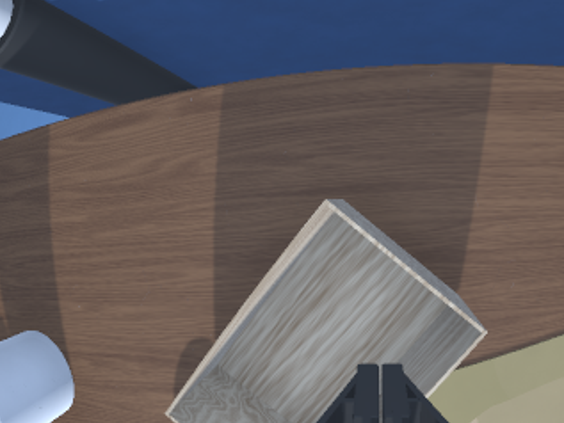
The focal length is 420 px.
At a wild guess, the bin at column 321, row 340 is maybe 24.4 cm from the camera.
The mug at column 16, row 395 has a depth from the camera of 28.9 cm.
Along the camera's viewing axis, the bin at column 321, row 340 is 29.8 cm out.
